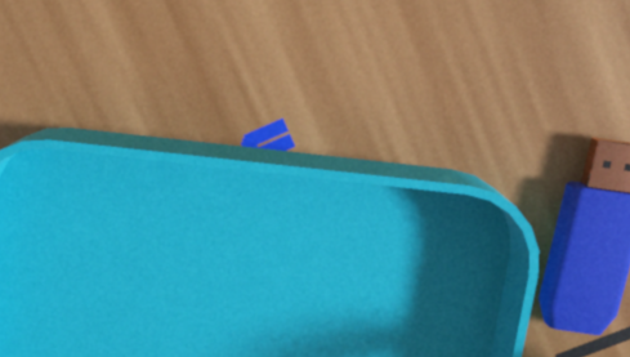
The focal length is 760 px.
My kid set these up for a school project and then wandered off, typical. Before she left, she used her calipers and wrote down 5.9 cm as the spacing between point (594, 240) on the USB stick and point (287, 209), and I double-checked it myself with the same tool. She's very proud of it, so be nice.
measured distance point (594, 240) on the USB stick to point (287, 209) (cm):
5.9
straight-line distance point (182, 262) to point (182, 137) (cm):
2.5
